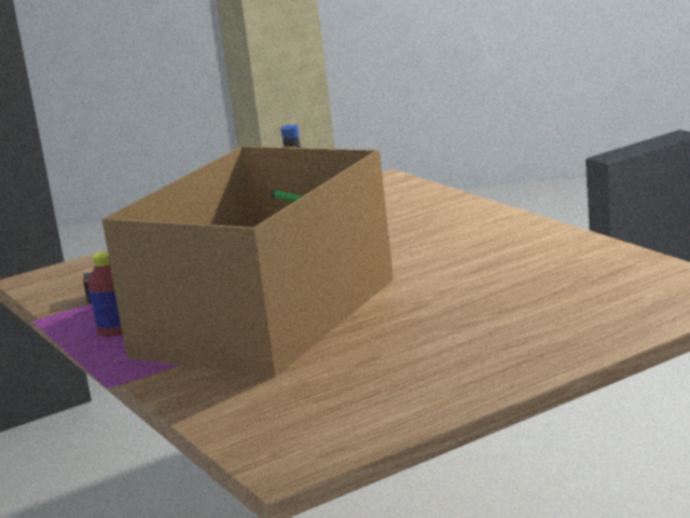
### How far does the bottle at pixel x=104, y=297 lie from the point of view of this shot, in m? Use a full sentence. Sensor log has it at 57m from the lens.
Roughly 2.03m. The 57m figure must have the wrong number or unit.

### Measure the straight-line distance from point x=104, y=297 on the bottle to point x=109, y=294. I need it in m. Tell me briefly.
roughly 0.01m

